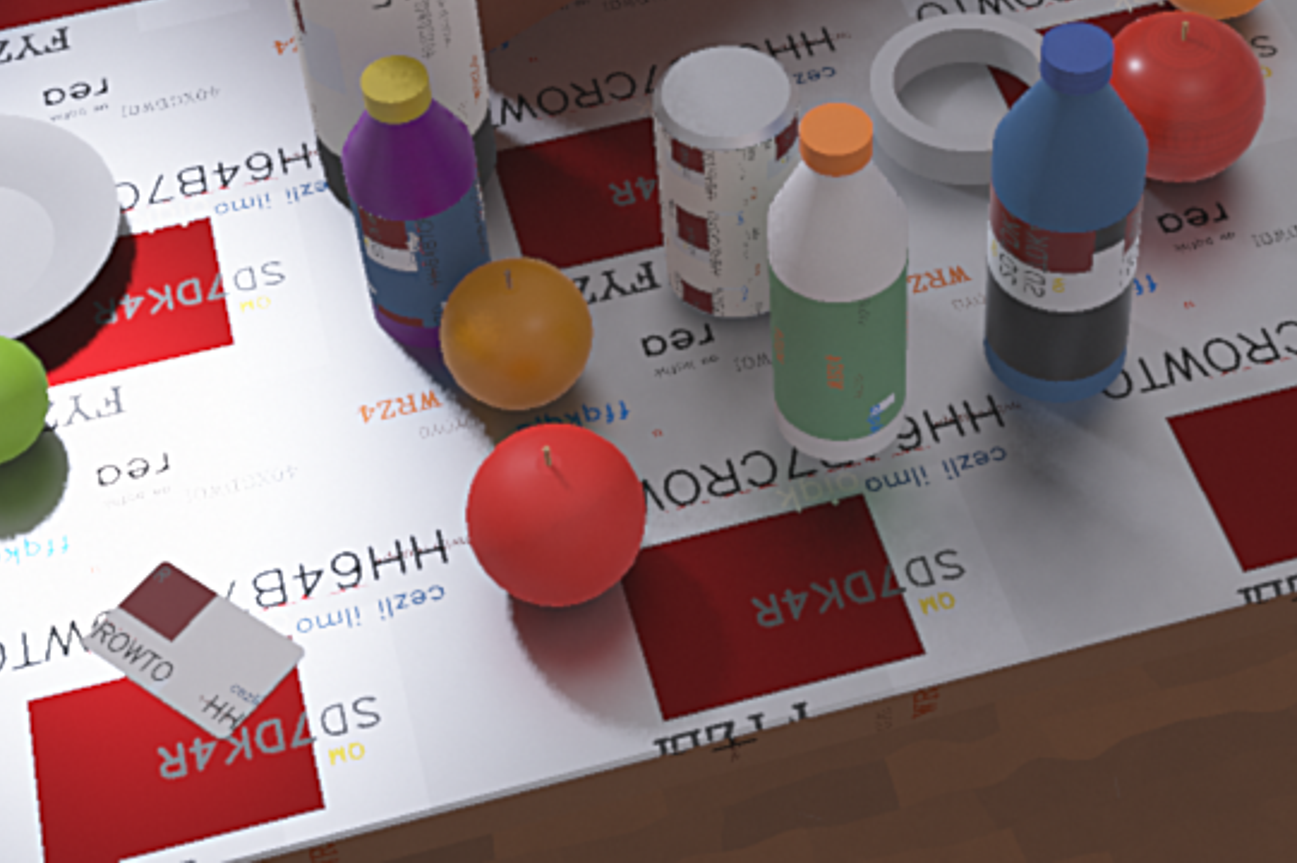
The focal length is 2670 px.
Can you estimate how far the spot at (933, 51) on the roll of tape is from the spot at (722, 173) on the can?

21.9 centimeters

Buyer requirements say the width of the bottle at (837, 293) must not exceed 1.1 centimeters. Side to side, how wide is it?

5.8 centimeters

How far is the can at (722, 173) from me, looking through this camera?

118.8 centimeters

